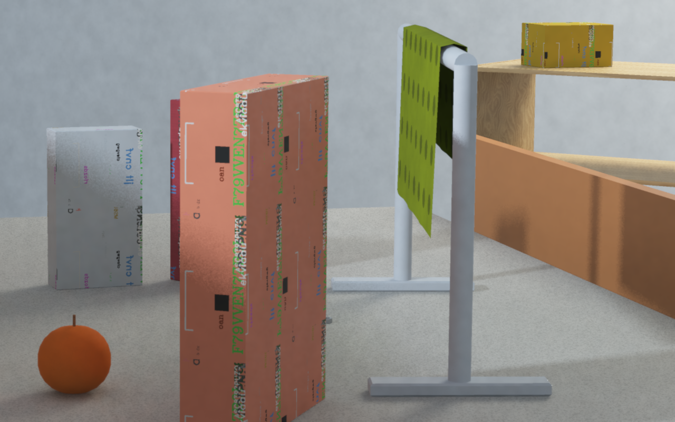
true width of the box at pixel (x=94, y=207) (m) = 0.11
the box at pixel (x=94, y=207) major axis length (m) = 0.18
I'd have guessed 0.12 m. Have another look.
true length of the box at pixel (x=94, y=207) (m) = 0.18
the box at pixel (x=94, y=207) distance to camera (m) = 2.28
